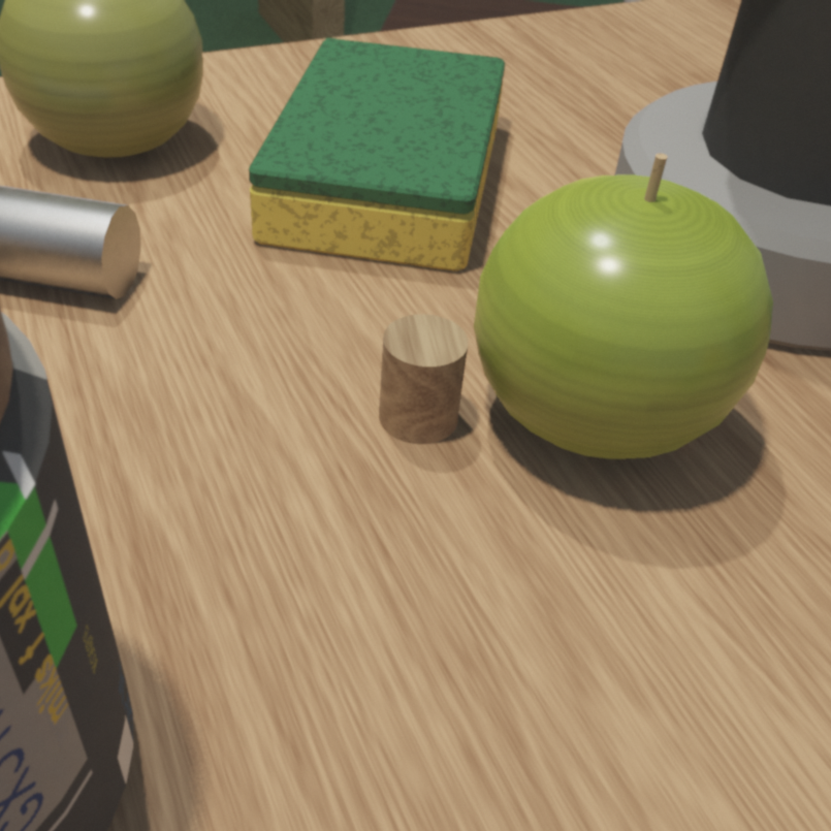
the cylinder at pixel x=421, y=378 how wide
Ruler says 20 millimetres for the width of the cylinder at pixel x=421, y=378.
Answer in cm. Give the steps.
True span = 2.0 cm (your figure)
So the width is 2.0 cm.
